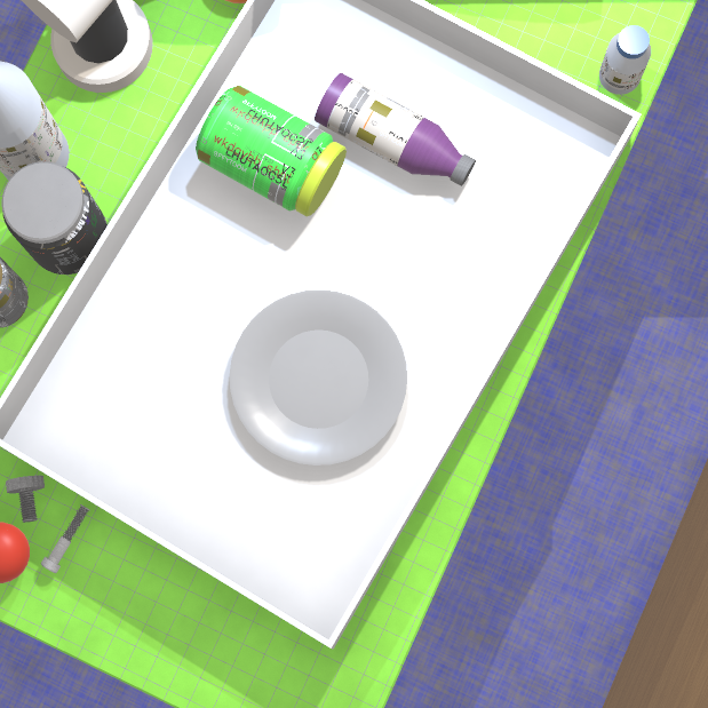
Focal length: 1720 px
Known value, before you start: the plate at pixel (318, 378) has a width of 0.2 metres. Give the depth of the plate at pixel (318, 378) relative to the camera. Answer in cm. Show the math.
Real span = 20.0 cm, as given
Edge pixels: (230, 377), (406, 377)
Span in the image = 406 − 230 = 176 px
Depth = focal length × real span / span in the image = 1720 × 20.0 / 176 = 195.5 cm
